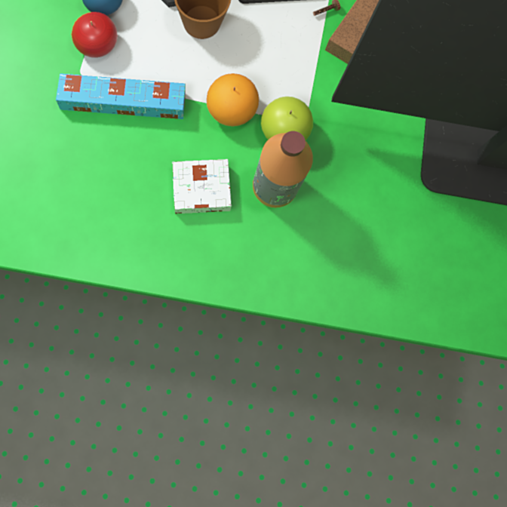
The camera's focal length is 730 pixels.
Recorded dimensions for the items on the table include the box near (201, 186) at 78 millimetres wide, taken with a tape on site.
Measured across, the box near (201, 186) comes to 78 millimetres.
